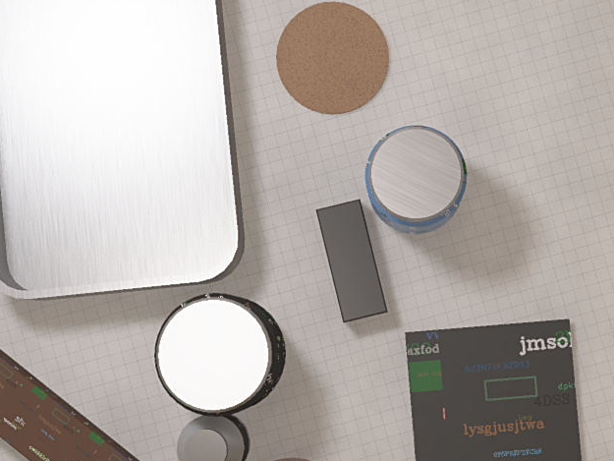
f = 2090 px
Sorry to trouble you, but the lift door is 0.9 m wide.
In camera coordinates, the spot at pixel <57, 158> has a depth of 1.6 m.
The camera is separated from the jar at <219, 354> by 1.5 m.
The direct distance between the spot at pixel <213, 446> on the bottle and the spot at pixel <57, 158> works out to 0.3 m.
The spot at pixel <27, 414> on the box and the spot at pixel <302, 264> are 0.2 m apart.
